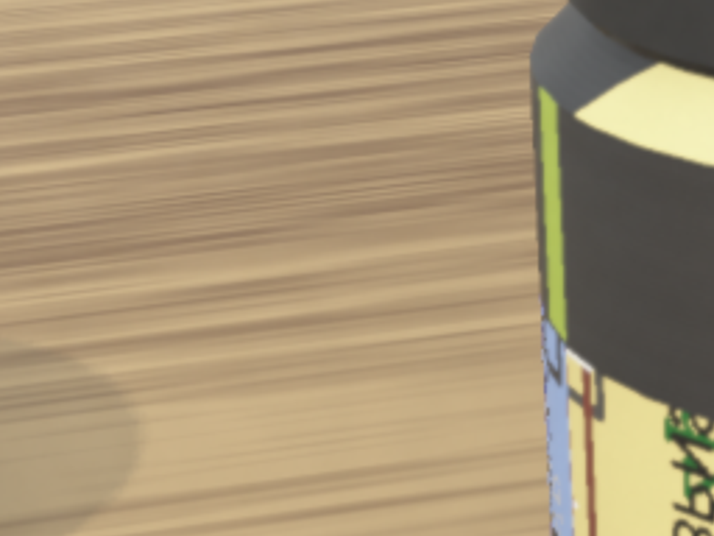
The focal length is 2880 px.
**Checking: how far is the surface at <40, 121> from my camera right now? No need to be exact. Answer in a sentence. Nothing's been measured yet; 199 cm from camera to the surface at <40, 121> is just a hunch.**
Measured from the camera, the surface at <40, 121> is 57 cm away.

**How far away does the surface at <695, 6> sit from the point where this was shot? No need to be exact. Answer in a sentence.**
Along the camera's viewing axis, the surface at <695, 6> is 23 cm out.

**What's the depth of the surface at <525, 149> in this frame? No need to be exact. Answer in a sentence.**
The z-distance from the camera to the surface at <525, 149> is 53 cm.

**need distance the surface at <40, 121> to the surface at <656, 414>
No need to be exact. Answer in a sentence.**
Measured in 3D, the distance from the surface at <40, 121> to the surface at <656, 414> is 33 cm.

